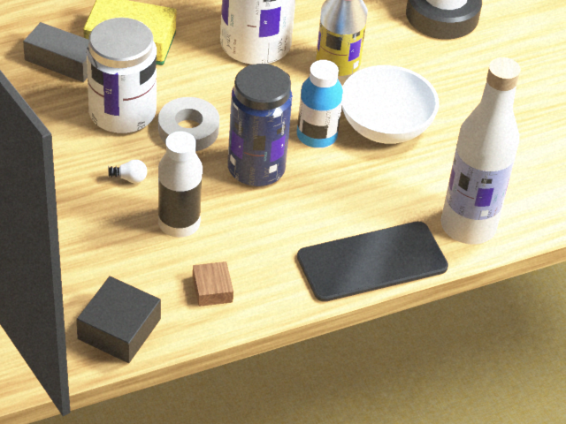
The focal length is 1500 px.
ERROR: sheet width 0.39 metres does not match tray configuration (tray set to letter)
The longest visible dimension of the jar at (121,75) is 0.13 metres.
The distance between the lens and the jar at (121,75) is 1.65 metres.
